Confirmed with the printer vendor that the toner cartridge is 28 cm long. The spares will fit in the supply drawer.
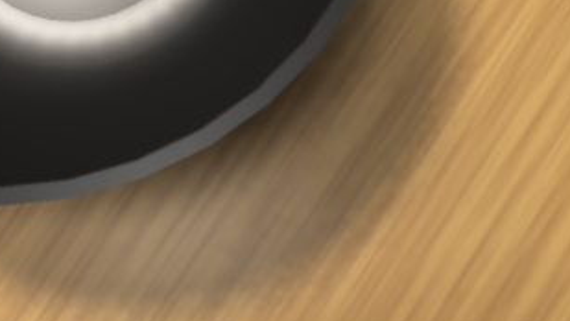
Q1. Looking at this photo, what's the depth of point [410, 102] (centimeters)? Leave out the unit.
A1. 15.2

